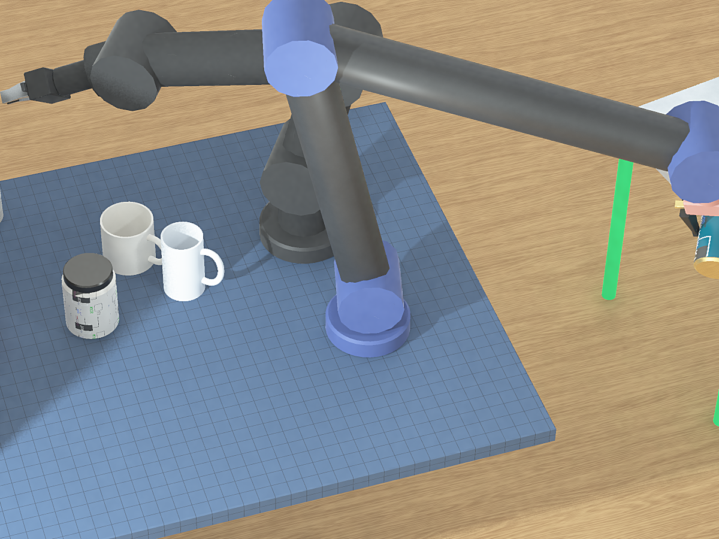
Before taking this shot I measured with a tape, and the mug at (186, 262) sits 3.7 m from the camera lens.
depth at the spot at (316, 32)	3.25 m
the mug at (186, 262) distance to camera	3.7 m
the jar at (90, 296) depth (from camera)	3.62 m
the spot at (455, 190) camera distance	4.99 m
